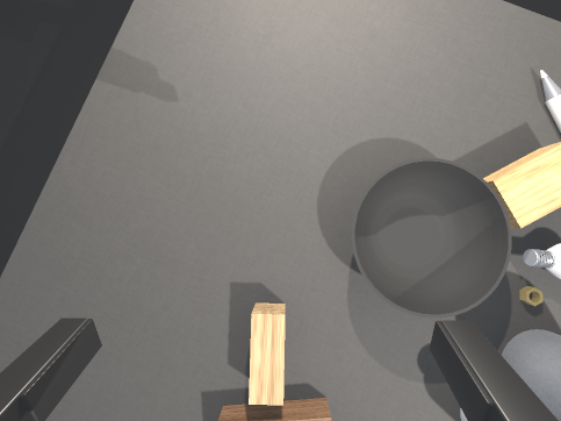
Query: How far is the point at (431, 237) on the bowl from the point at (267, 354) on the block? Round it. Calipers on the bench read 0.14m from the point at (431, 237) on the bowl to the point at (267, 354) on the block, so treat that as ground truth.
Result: 0.14m
